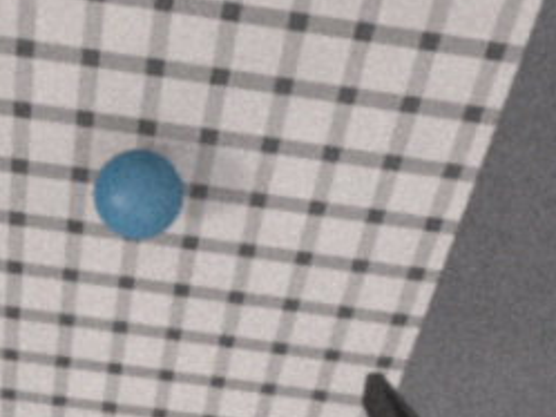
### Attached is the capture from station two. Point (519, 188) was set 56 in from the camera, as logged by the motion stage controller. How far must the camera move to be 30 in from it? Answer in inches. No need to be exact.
26

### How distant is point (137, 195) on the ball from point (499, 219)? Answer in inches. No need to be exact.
47

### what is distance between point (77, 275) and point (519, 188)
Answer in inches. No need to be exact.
45

